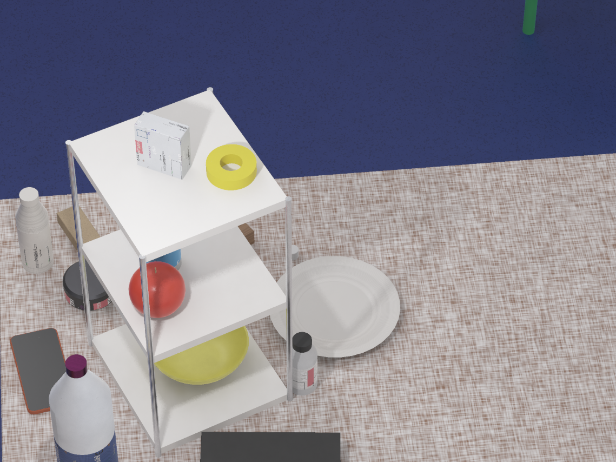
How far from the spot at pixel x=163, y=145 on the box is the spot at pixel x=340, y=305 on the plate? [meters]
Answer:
Approx. 0.59 m.
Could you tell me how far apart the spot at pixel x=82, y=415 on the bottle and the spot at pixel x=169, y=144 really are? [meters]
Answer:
Approx. 0.4 m.
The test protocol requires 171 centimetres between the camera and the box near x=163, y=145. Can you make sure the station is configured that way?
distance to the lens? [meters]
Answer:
Approx. 3.15 m.
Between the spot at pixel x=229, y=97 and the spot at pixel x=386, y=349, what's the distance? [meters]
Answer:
Approx. 1.74 m.
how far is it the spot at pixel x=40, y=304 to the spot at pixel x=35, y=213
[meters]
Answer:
Approx. 0.15 m.
